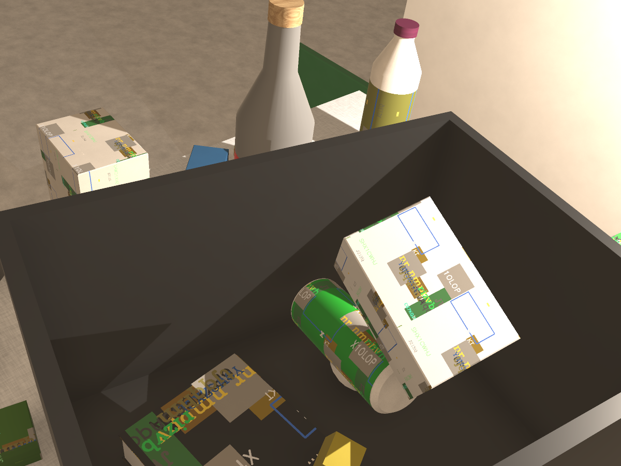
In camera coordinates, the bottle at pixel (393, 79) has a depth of 798 mm.
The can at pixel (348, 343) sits 501 mm from the camera.
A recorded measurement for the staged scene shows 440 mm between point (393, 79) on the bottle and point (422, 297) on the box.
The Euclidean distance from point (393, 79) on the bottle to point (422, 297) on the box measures 440 mm.
